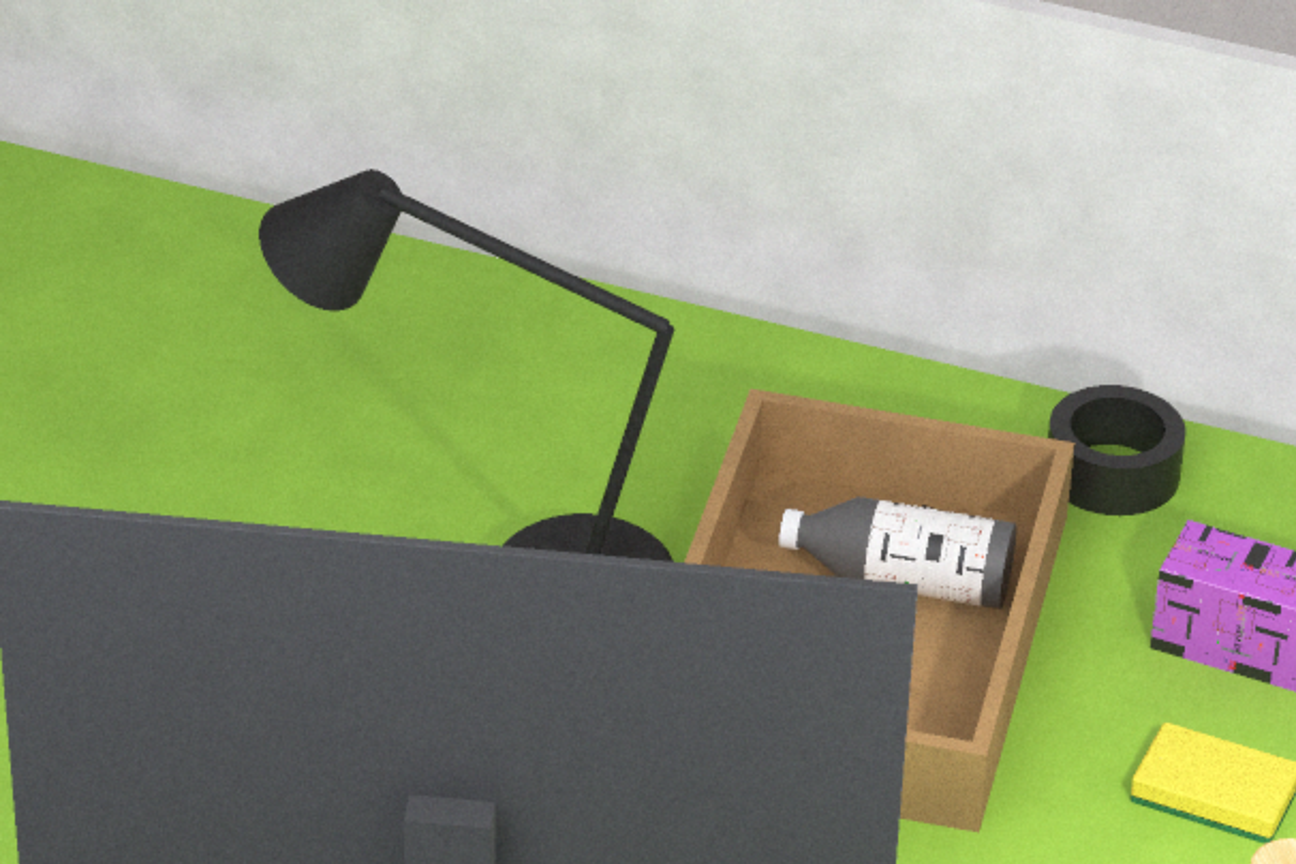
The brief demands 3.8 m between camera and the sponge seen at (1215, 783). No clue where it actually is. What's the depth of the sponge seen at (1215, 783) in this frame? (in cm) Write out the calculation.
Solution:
Real span: about 11.2 cm
Endpoints: (1143, 760), (1288, 805)
Span in pixels = sqrt((1288 - 1143)^2 + (805 - 760)^2) = 152 px
Focal length: about 4590 px
Distance = focal length * real span / span in pixels = 4590 * 11.2 / 152 = 338.2 cm
